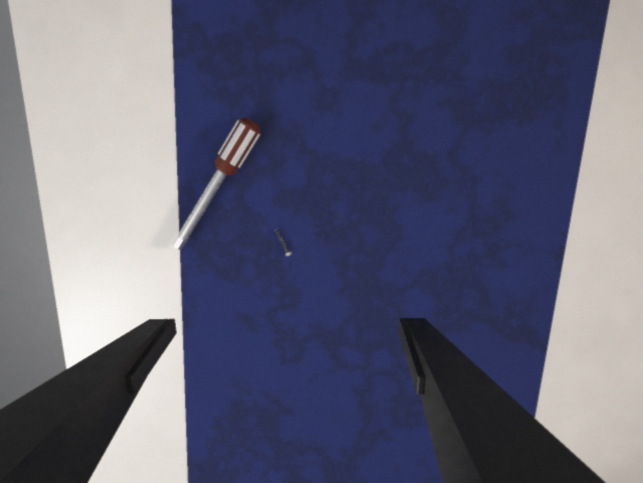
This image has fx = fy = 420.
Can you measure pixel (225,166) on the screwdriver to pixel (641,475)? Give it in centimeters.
Approx. 46.8 centimeters
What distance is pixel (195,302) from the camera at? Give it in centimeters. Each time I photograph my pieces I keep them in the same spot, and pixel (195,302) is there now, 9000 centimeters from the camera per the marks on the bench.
That 9000 centimeters doesn't fit this picture. I'd estimate 37.1 centimeters.
